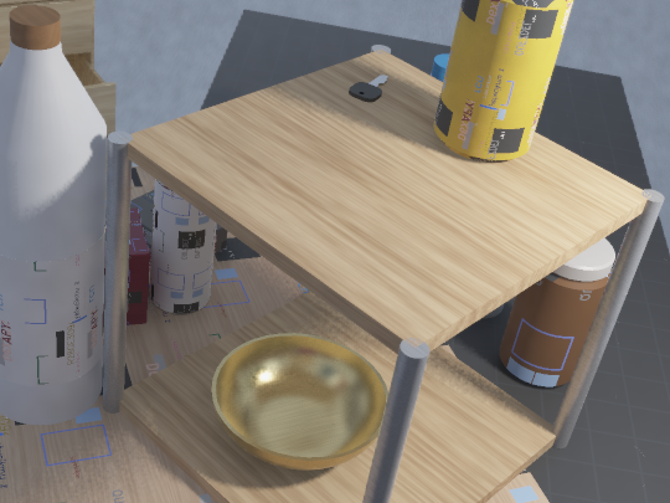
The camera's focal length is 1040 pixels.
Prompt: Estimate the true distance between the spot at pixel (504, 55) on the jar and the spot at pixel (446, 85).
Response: ~0.056 meters

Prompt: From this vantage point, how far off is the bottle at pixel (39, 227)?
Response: ~0.681 meters

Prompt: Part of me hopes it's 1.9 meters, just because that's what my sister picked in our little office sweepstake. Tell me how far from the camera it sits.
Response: ~0.681 meters

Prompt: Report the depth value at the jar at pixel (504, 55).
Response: ~0.661 meters

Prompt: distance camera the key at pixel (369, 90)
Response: ~0.768 meters

